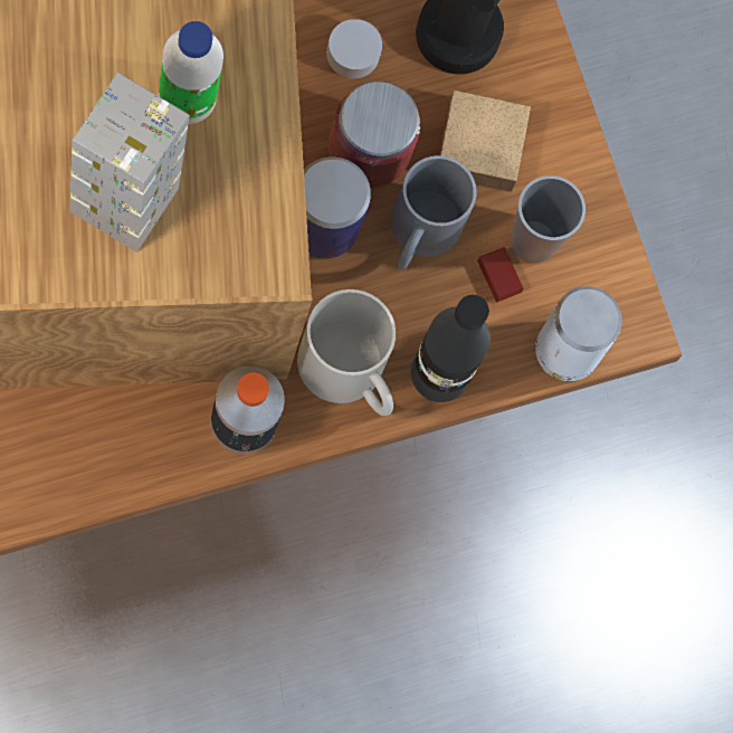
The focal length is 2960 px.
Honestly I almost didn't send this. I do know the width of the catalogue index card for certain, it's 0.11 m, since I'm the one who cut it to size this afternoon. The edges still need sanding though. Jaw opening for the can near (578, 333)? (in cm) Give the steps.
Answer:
Distance ≈ 285.8 cm
Edge pixels: (550, 315), (606, 352)
Size in the image = √((606 − 550)² + (352 − 315)²) = 67 px
Real size = distance × size in the image ÷ focal length = 285.8 × 67 ÷ 2960 = 6.5 cm
